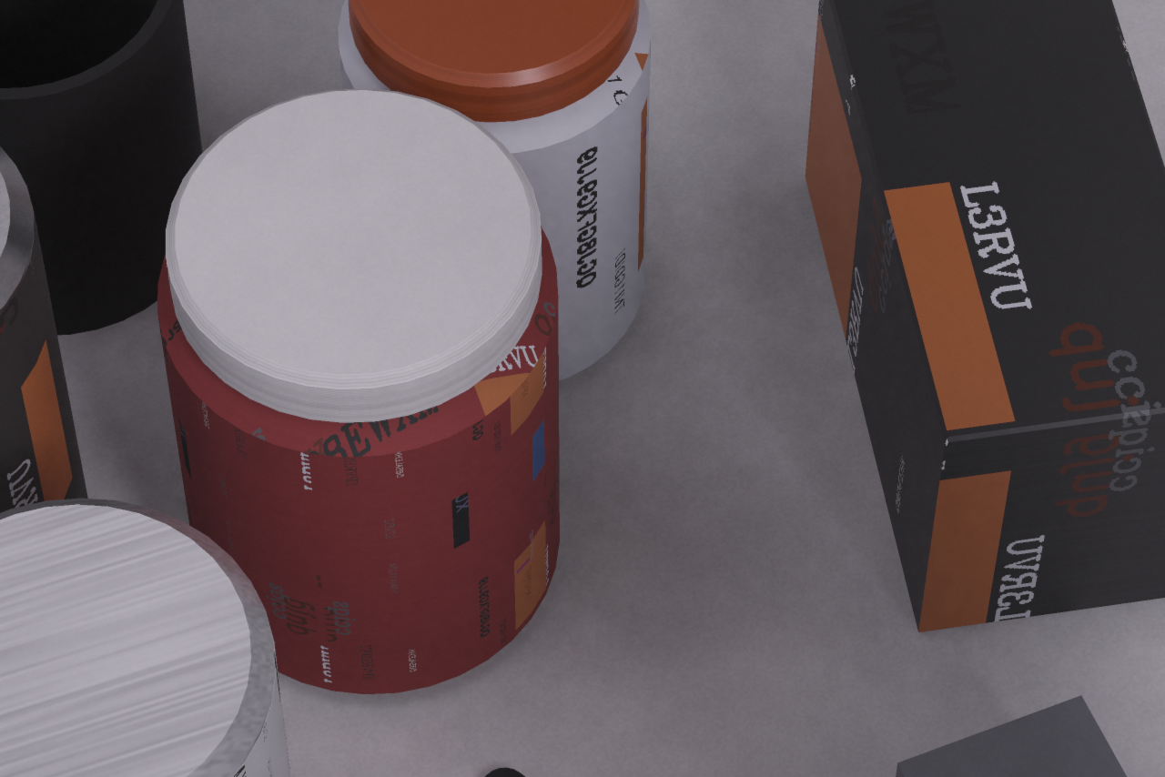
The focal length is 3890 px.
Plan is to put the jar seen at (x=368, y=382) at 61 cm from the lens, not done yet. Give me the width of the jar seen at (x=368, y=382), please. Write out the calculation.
Depth ≈ 76.2 cm
Edge pixels: (171, 396), (558, 386)
Span in pixels = √((558 - 171)² + (396 - 386)²) = 387 px
Actual span = depth × span in pixels / focal length = 76.2 × 387 / 3890 = 7.6 cm
